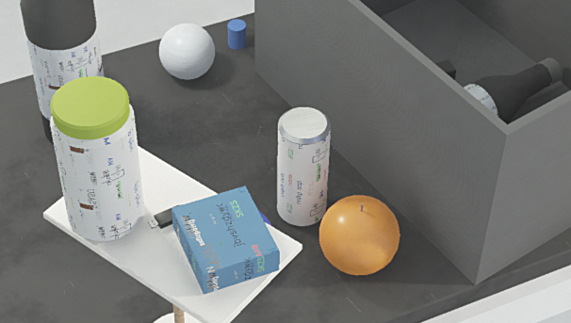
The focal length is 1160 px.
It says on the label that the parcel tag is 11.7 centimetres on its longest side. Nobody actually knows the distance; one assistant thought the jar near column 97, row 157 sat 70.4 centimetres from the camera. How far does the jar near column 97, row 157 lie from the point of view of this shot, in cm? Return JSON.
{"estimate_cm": 91.9}
